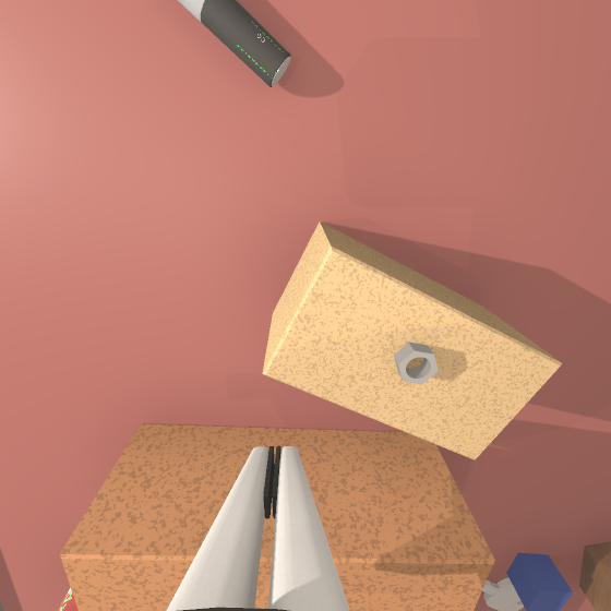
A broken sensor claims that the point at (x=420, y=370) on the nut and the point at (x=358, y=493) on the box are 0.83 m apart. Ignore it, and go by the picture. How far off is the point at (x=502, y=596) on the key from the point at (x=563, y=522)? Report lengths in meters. 0.067
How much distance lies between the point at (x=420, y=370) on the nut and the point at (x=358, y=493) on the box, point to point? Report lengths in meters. 0.067
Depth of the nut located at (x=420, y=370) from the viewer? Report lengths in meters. 0.092
